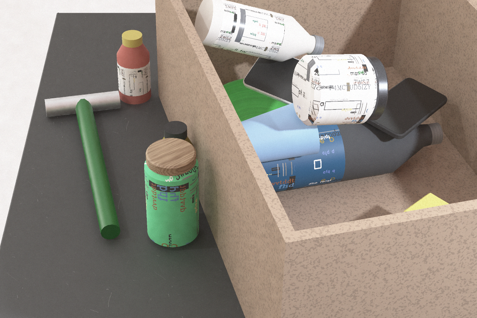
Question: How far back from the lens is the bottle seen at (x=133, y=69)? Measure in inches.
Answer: It's 56 inches away.

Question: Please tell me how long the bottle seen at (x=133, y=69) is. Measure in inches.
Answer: 4.5 inches, roughly.

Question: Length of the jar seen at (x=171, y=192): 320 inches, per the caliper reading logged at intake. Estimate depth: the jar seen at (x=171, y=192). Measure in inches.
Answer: Somewhere near 45.1 inches.

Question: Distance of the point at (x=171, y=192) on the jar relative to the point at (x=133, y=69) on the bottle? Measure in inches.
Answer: Just about 13.3 inches.

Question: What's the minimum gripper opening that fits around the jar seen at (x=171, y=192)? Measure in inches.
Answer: I'd say 2.5 inches.

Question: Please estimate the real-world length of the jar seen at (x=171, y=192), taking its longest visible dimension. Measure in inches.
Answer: That 320 inches doesn't fit this picture. I'd estimate 5.5 inches.

